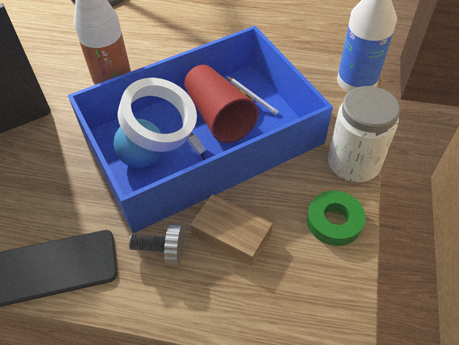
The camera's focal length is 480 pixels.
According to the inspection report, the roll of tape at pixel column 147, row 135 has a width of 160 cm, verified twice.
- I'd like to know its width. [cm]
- Roughly 9.8 cm. The 160 cm figure must have the wrong number or unit.
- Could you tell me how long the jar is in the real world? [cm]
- 12.7 cm
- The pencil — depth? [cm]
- 72 cm
